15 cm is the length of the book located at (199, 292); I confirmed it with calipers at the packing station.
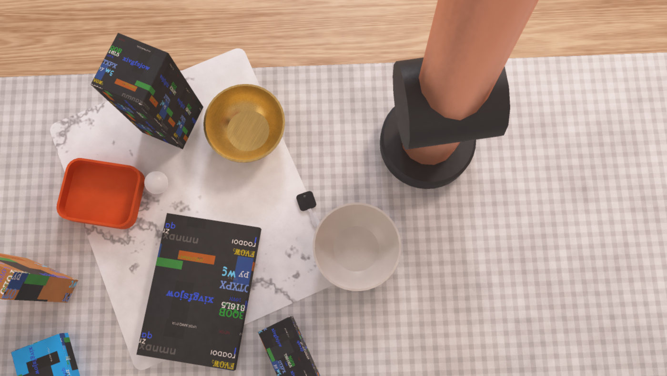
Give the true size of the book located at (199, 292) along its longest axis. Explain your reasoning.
True size ≈ 15.0 cm (as stated)
No estimate is needed, so the answer is 15.0 cm.
